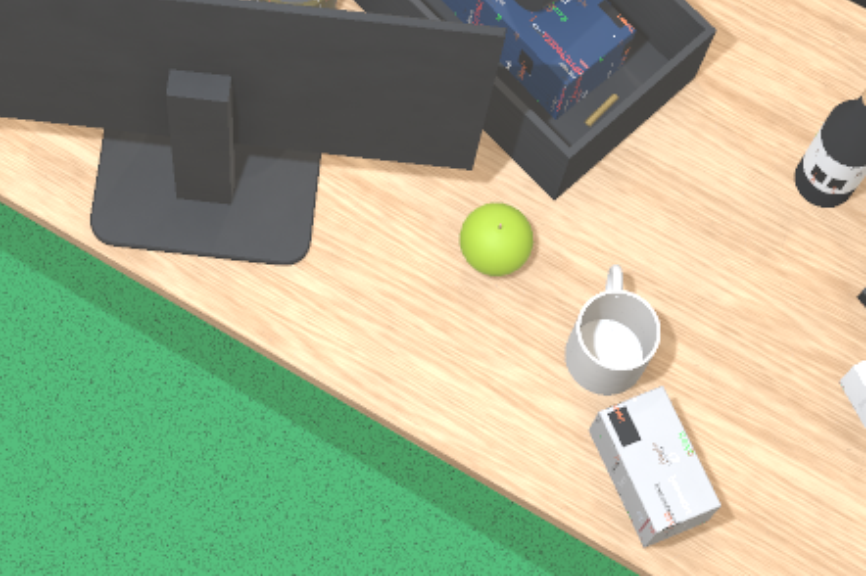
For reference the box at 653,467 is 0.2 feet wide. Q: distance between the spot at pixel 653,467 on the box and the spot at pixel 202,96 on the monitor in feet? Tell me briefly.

It comes to 1.3 feet.

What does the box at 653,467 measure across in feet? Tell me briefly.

No need to estimate: it's 0.2 feet.

